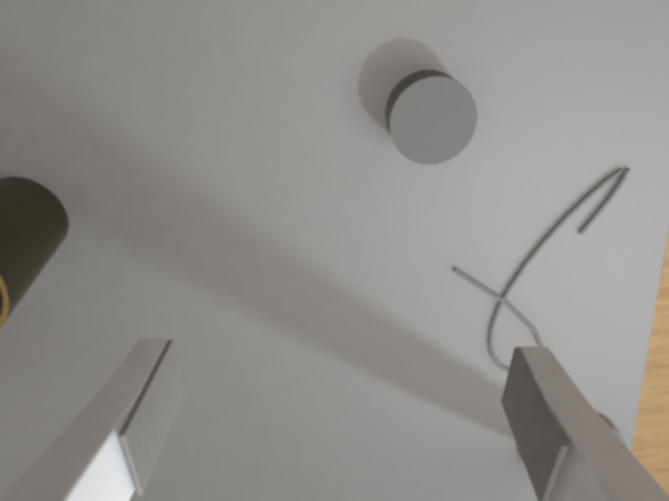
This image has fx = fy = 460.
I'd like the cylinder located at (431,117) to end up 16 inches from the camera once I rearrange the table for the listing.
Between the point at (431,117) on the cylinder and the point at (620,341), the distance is 11 inches.
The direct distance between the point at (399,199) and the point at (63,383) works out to 13 inches.
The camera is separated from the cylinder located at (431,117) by 11 inches.
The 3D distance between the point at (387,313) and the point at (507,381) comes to 10 inches.
